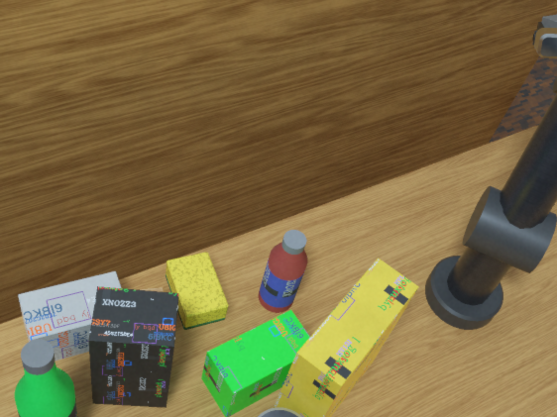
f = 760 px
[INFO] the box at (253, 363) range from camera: 940 mm
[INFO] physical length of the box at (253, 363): 144 mm
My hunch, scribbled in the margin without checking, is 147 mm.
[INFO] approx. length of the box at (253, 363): 144 mm
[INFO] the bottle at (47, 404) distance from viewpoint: 779 mm
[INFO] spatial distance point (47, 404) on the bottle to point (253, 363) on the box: 255 mm
